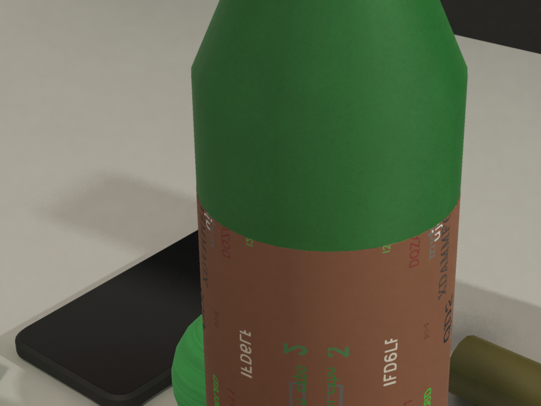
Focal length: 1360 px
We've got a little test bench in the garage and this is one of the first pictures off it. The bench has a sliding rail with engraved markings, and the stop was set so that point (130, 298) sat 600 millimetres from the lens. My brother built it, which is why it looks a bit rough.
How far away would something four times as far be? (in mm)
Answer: 2400 millimetres.
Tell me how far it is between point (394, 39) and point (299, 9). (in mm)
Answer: 26 millimetres.
